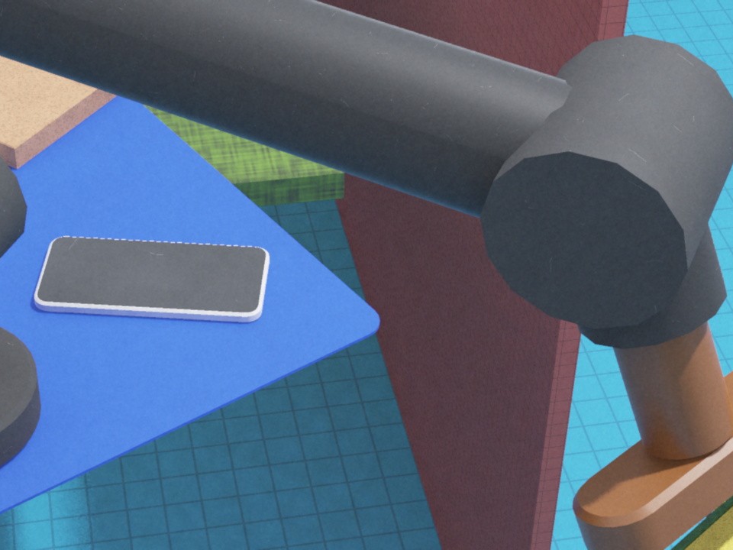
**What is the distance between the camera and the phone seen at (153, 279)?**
That's 47.3 inches.

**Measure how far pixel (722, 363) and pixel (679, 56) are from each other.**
Estimated: 61.2 inches.

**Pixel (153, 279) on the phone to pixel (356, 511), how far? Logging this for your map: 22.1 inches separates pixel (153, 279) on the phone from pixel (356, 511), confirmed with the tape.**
It's 22.1 inches.

